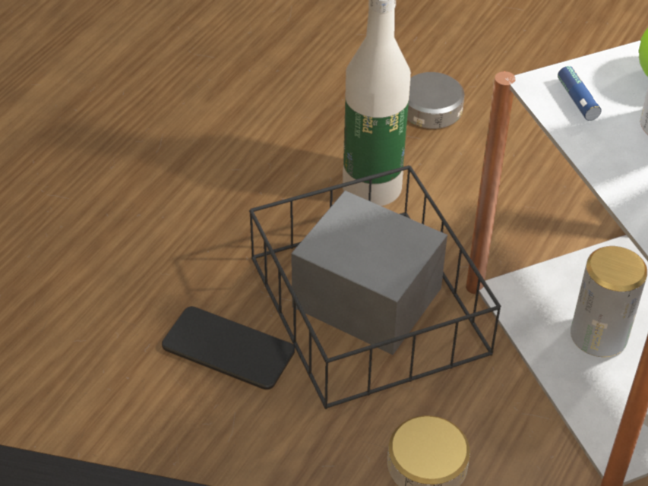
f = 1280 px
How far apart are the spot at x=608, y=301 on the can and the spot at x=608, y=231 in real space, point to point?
0.24 meters
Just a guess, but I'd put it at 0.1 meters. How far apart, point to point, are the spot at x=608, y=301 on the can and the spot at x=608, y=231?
0.24 meters
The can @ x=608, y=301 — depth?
1.38 meters
